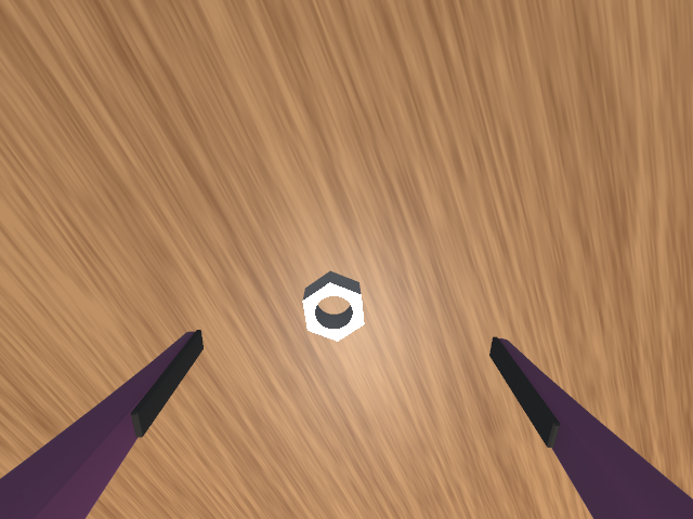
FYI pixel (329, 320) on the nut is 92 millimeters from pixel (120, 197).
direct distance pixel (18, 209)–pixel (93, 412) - 113 millimeters.
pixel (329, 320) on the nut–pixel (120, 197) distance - 92 millimeters.
